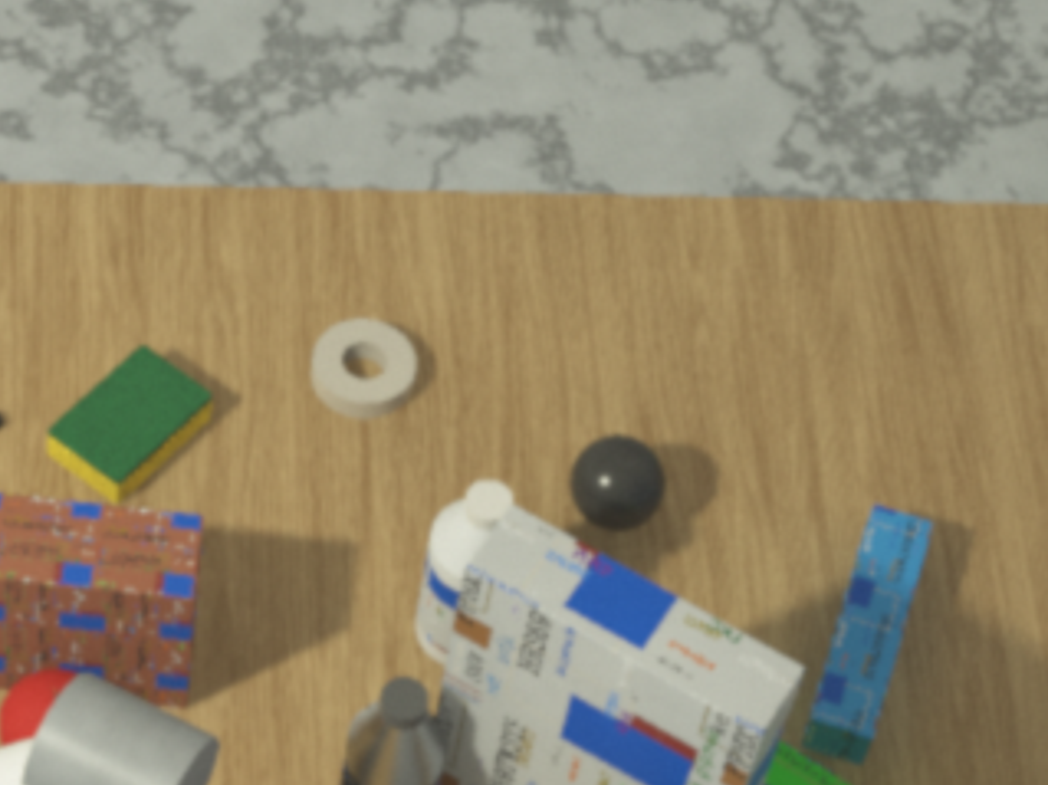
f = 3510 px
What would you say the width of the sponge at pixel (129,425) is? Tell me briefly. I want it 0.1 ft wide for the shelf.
The sponge at pixel (129,425) has a width of 0.2 ft.

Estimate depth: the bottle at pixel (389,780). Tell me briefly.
Along the camera's viewing axis, the bottle at pixel (389,780) is 7 ft out.

